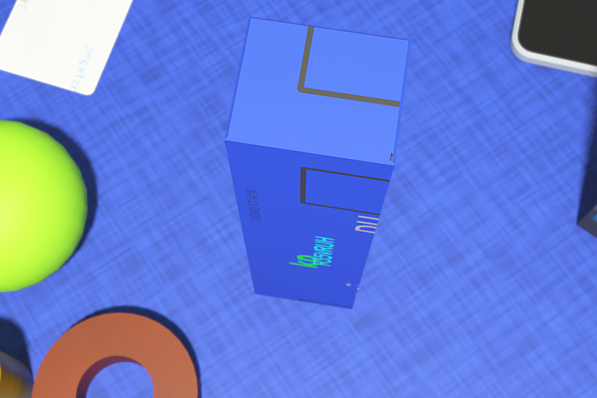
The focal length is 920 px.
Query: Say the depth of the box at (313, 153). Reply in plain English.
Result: The camera is 0.235 m from the box at (313, 153).
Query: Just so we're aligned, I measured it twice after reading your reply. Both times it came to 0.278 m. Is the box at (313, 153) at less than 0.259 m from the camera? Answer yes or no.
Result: no
